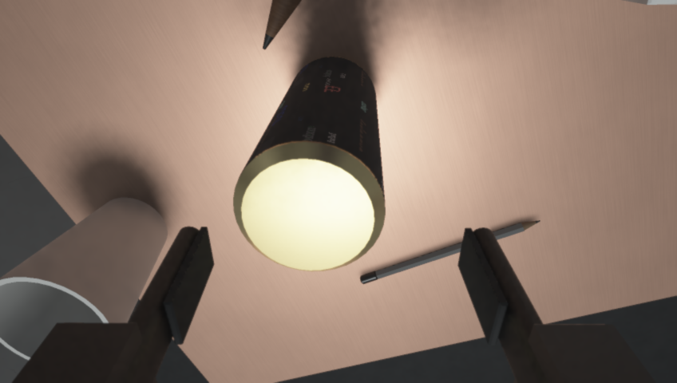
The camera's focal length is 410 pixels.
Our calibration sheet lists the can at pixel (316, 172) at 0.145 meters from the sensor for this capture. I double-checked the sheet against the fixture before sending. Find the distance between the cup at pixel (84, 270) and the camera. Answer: 0.252 meters
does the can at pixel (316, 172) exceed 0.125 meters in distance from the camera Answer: yes
